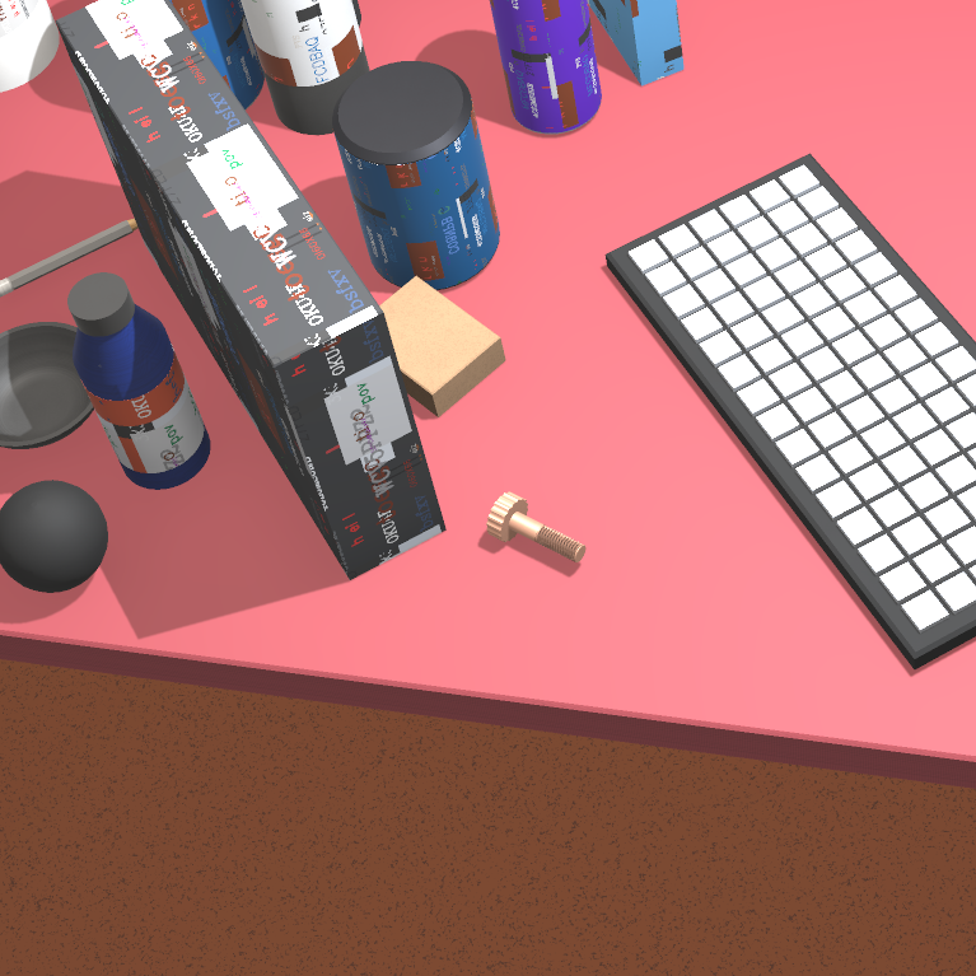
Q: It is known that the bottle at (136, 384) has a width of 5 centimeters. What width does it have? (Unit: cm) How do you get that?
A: Real span ≈ 5.0 cm (as stated)
No estimate is needed, so the answer is 5.0 cm.
